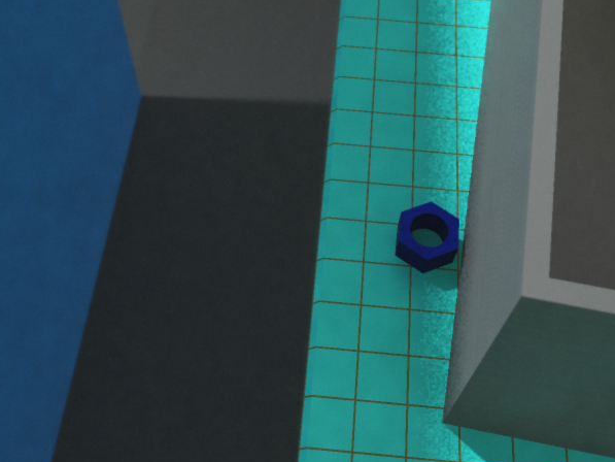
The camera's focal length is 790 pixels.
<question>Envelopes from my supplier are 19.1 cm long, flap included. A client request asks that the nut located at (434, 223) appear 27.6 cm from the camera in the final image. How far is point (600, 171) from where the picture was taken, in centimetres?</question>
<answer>23.1 cm</answer>
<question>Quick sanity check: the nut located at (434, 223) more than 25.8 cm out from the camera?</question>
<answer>No</answer>
